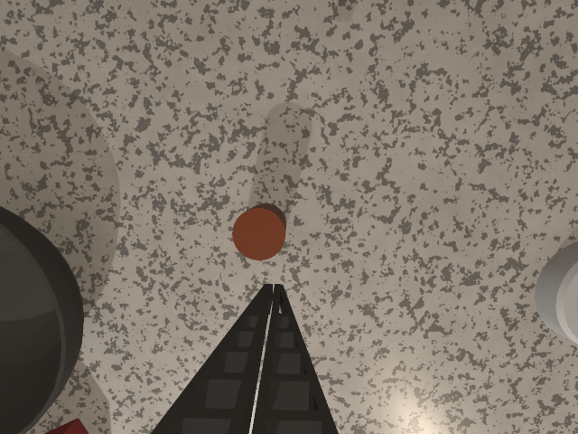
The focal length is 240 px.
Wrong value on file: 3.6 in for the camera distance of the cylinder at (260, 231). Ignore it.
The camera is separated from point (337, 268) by 8.2 in.
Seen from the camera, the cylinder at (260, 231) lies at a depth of 6.3 in.
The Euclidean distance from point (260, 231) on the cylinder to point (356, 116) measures 4.7 in.
